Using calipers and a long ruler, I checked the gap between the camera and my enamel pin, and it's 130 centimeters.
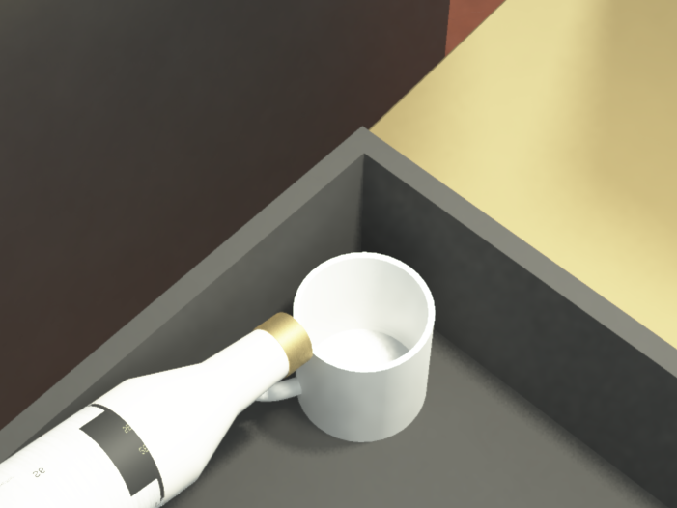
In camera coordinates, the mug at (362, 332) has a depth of 86 centimeters.
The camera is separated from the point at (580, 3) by 102 centimeters.
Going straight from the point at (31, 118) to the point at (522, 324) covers 36 centimeters.
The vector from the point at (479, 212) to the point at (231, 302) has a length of 14 centimeters.
